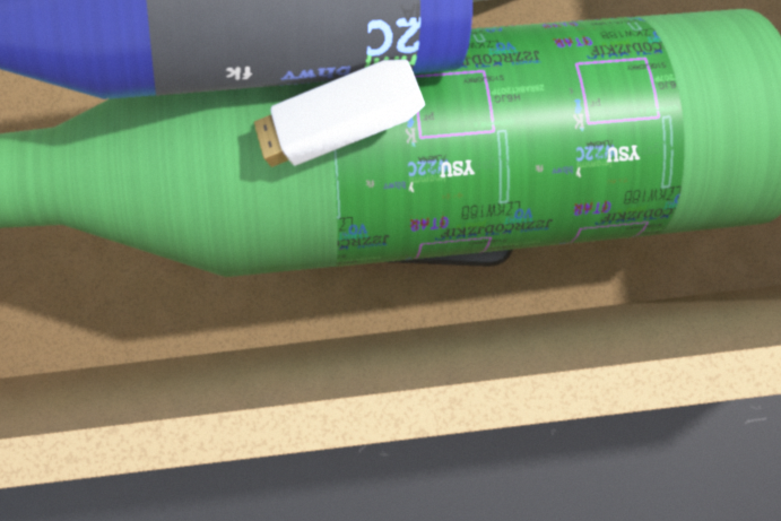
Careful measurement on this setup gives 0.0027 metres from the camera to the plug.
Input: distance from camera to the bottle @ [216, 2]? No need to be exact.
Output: approx. 0.27 metres
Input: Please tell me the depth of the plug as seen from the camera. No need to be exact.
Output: I think there's been a mix-up: it looks like 0.29 metres, not 0.0027 metres.
